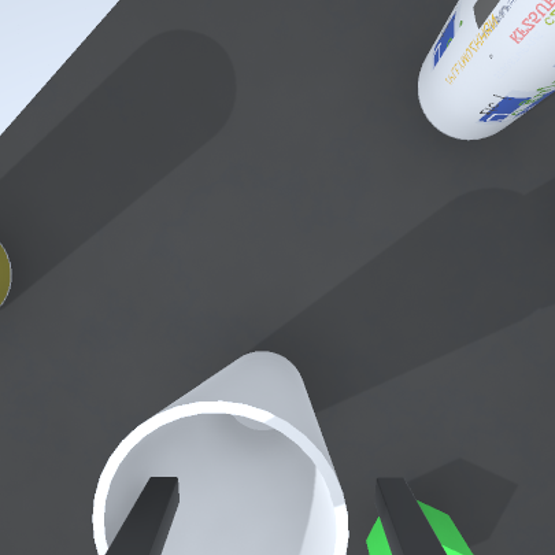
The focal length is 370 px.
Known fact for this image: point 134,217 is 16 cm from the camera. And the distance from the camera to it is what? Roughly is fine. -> 16 cm.
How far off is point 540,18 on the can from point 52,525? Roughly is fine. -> 25 cm.
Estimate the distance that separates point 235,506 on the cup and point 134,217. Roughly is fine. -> 12 cm.
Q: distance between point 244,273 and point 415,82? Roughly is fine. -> 10 cm.
